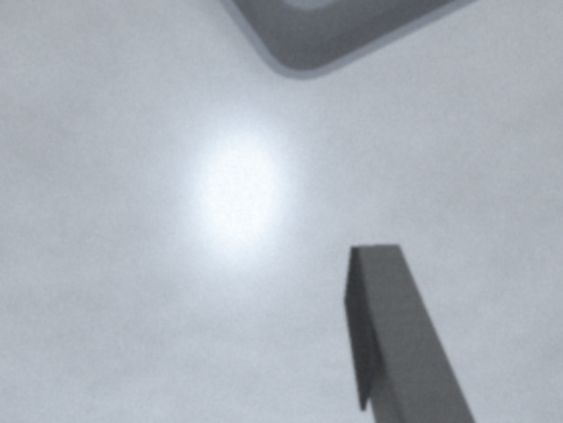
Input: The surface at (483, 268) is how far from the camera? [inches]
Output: approximately 19 inches
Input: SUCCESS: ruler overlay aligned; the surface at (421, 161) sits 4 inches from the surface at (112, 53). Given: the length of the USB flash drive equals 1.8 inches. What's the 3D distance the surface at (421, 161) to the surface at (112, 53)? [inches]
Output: 4 inches
